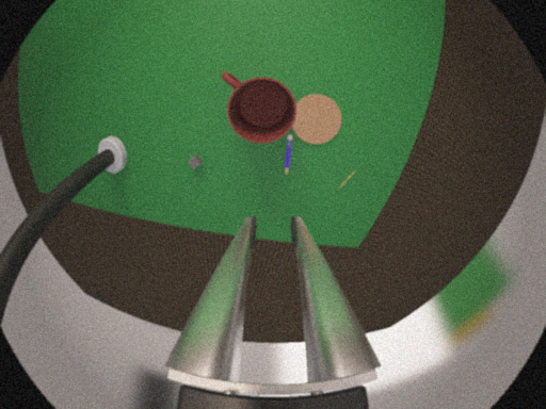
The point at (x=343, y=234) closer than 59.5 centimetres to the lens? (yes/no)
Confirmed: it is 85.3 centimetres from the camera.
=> No.
